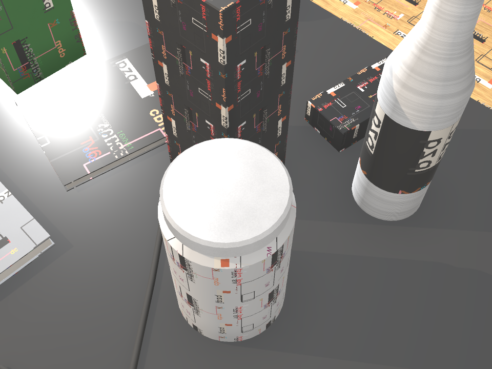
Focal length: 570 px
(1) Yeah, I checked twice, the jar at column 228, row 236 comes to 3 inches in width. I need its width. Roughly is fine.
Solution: 3 inches.
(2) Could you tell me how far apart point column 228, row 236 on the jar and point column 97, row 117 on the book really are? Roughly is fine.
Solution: 11 inches.
